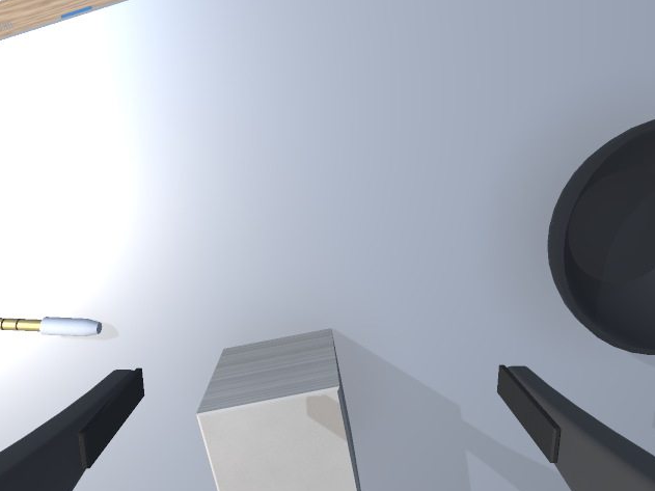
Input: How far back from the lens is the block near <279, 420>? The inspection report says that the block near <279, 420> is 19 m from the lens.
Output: I think there's been a mix-up: it looks like 18.7 centimetres, not 19 m.
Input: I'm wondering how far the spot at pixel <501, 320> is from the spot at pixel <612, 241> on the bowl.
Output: about 7.5 centimetres
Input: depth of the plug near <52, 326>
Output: about 23.2 centimetres
